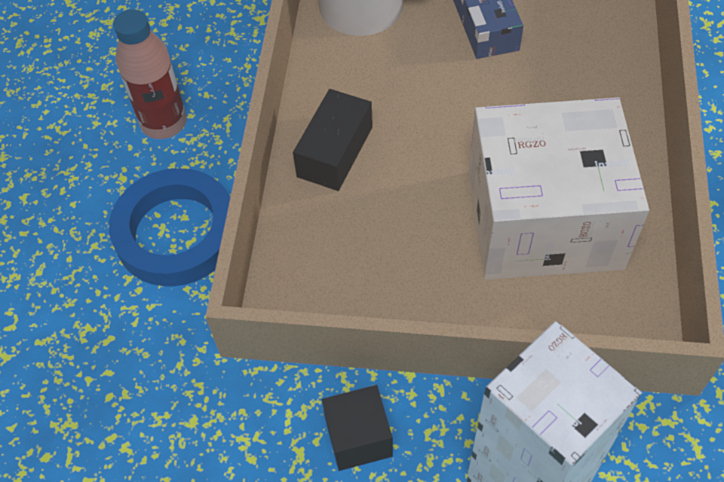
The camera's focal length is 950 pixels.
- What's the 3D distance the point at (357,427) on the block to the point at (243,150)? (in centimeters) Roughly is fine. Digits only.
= 27
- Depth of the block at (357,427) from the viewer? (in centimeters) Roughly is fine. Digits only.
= 73
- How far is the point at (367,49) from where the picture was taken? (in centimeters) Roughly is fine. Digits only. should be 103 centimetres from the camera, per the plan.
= 99
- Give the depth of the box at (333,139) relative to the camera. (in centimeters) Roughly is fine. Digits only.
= 87
